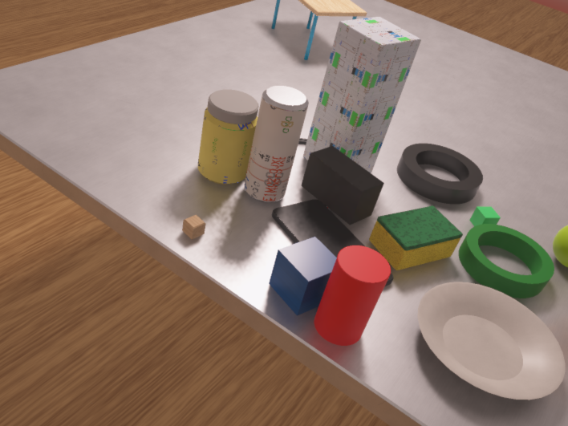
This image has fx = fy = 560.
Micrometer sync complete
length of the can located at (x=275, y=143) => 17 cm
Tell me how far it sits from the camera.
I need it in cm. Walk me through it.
Real span = 17.0 cm (from the question)
Endpoints: (259, 201), (288, 86)
Span in pixels = √((288 - 259)² + (201 - 86)²) = 119 px
Depth = focal length × real span / span in pixels = 560 × 17.0 / 119 = 80.0 cm
